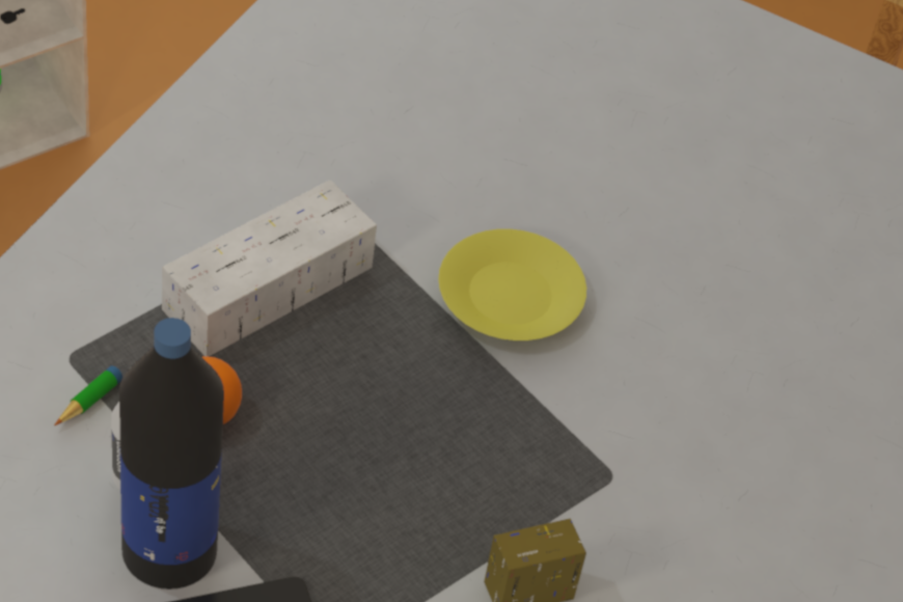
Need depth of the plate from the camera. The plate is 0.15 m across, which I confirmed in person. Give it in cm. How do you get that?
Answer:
Real size ~ 15.0 cm (your figure)
Endpoints: (439, 284), (585, 284)
Size in pixels = 585 - 439 = 146 px
Focal length ~ 2210 px
Depth = focal length * real size / size in pixels = 2210 * 15.0 / 146 = 227.1 cm
